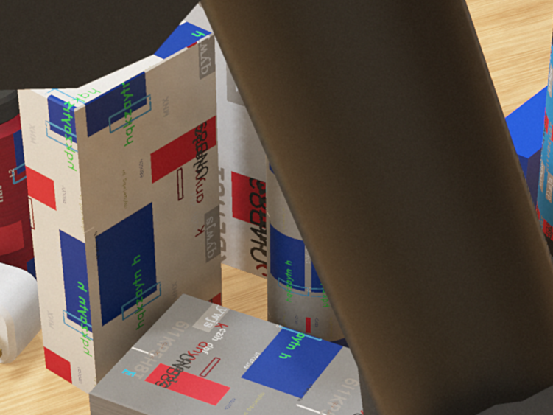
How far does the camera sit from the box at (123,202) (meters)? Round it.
0.91 metres.
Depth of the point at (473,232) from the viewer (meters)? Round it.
0.61 metres.
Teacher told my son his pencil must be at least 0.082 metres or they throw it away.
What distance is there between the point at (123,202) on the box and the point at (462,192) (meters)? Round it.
0.34 metres.
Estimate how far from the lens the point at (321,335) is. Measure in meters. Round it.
0.96 metres.
